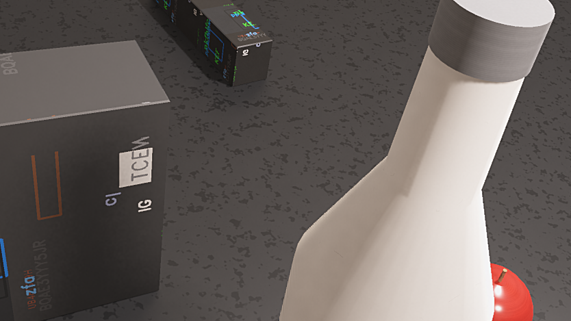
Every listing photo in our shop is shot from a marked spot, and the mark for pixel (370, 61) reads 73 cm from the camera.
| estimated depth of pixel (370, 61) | 73 cm |
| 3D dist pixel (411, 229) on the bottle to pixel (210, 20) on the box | 48 cm |
